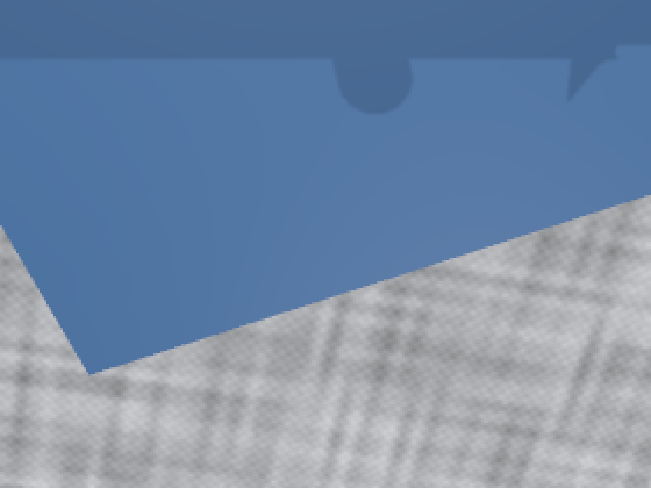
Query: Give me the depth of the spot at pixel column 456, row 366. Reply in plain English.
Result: Close to 103mm.
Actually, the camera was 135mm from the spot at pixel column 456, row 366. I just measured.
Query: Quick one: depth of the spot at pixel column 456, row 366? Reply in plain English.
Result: It's 135mm away.
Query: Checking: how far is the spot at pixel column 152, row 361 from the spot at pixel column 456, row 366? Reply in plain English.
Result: 36mm
